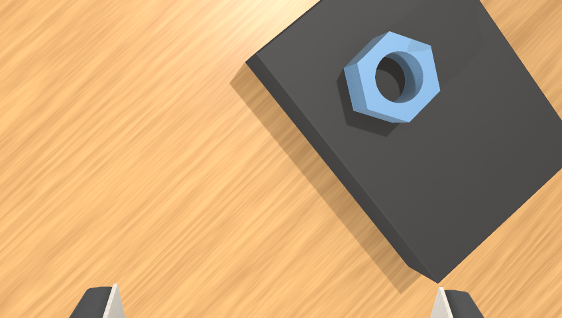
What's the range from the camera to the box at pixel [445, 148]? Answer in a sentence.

Relative to the camera, the box at pixel [445, 148] sits at a depth of 9.4 inches.

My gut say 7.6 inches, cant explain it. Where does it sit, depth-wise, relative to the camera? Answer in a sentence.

The box at pixel [445, 148] has a depth from the camera of 9.4 inches.

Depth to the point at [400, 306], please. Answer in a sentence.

The camera is separated from the point at [400, 306] by 10.8 inches.

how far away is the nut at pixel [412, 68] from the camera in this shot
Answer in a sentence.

In camera coordinates, the nut at pixel [412, 68] has a depth of 8.8 inches.

